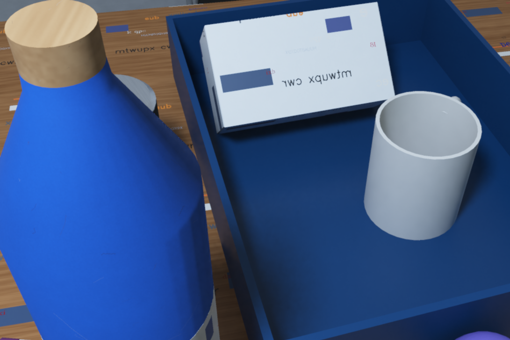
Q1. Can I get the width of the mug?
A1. Just about 8.1 cm.

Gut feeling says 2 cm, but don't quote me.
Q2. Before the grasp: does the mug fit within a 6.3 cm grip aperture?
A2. No

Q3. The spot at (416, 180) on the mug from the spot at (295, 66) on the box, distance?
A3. Somewhere around 17.1 cm.

